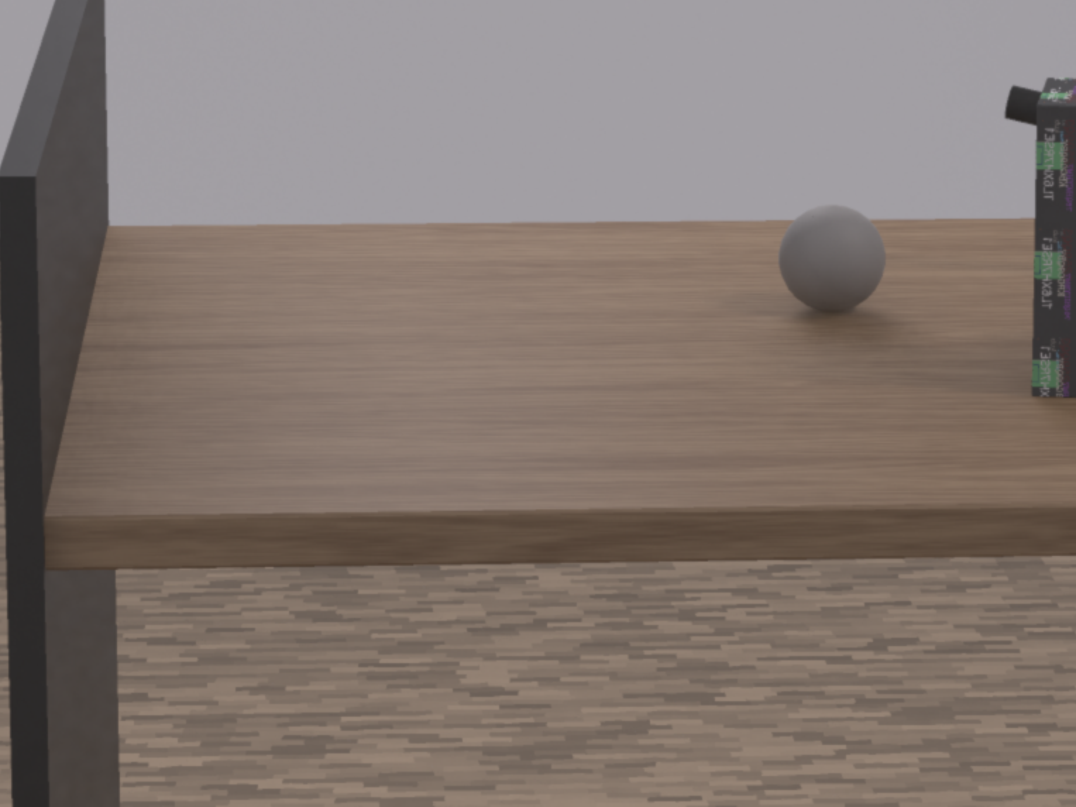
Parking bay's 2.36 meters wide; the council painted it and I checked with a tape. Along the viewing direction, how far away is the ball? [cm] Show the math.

Real span ~ 6.6 cm
Endpoints: (794, 295), (869, 220)
Span in the image = sqrt((869 - 794)**2 + (295 - 220)**2) = 106 px
Focal length ~ 5390 px
Distance = focal length * real span / span in the image = 5390 * 6.6 / 106 = 335.6 cm
